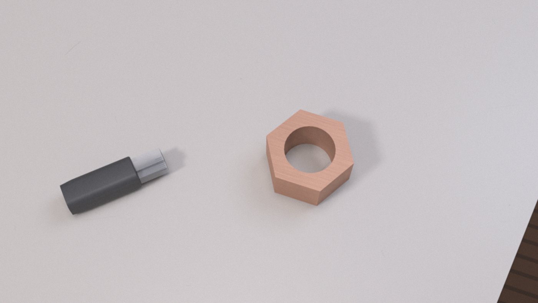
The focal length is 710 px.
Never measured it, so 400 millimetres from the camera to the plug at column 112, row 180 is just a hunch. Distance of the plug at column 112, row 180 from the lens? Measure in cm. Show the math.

True size ≈ 1.7 cm
Edges: (108, 164), (121, 196)
Size in pixels = √((121 − 108)² + (196 − 164)²) = 35 px
Depth = focal length × true size / size in pixels = 710 × 1.7 / 35 = 34.5 cm
